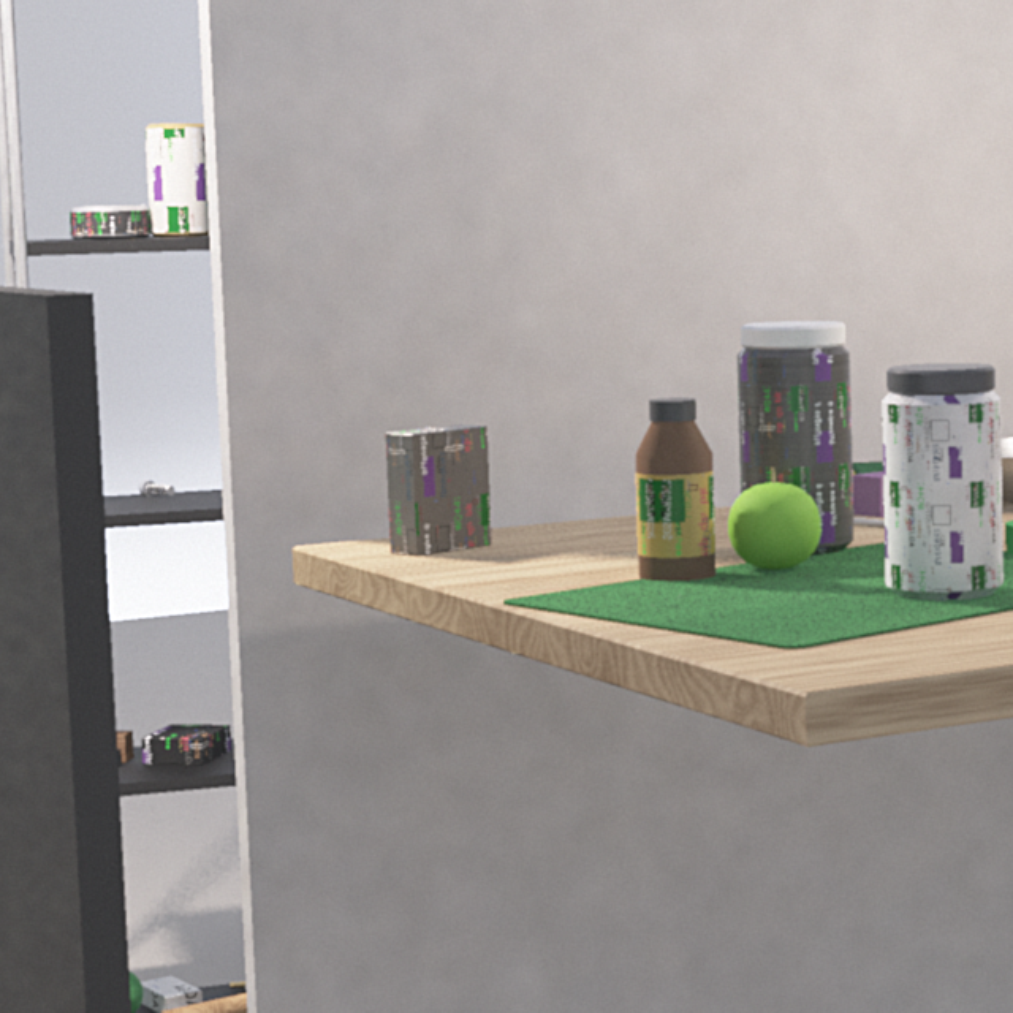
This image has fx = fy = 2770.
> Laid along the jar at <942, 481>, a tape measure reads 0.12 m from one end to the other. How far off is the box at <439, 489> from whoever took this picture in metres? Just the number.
1.66
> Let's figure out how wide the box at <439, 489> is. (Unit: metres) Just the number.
0.06
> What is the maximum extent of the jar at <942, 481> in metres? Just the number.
0.12
